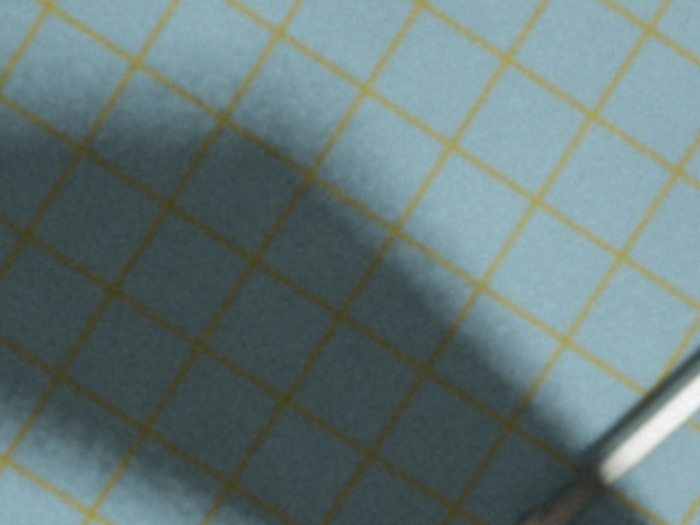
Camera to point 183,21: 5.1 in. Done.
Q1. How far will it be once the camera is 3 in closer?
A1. 2.1 in

